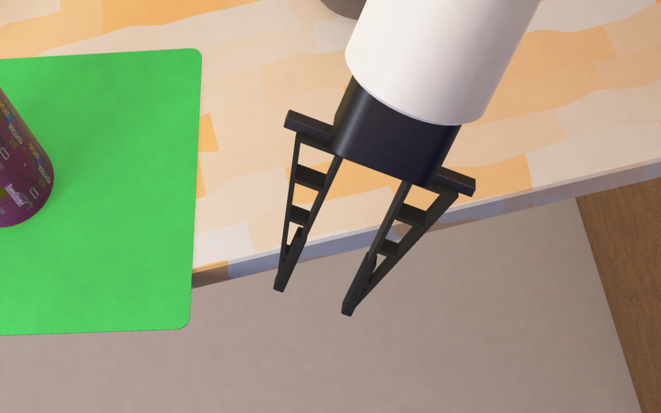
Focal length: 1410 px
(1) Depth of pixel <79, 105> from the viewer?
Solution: The depth is 0.975 metres.
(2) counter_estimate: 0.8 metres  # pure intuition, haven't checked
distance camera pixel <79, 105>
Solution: Looks like 0.975 metres.
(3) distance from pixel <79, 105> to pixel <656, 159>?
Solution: The distance is about 0.39 metres.
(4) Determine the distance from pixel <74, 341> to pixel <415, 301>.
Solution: It's about 0.455 metres.
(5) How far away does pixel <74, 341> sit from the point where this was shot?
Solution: It's 1.875 metres away.
